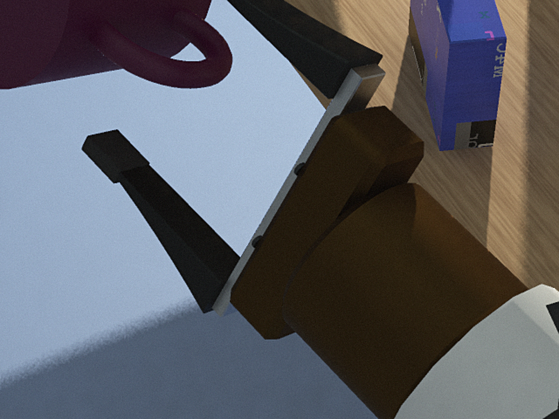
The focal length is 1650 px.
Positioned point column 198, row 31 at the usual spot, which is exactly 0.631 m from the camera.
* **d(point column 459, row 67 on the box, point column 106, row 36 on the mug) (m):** 0.27
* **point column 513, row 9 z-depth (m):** 0.94
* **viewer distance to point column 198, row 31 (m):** 0.631
